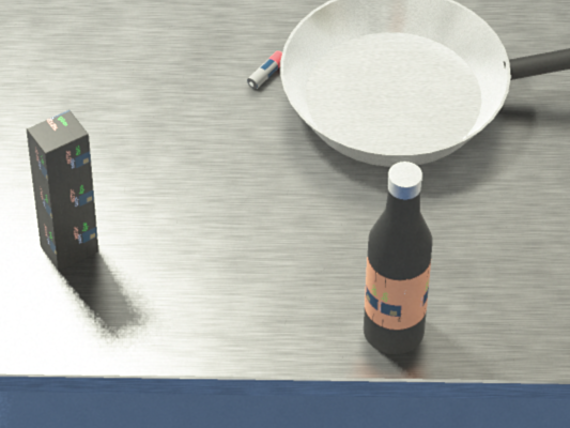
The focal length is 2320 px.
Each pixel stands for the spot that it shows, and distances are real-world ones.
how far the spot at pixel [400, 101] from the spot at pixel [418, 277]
0.34 meters
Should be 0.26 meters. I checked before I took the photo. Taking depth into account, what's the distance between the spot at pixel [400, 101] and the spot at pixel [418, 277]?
0.26 meters
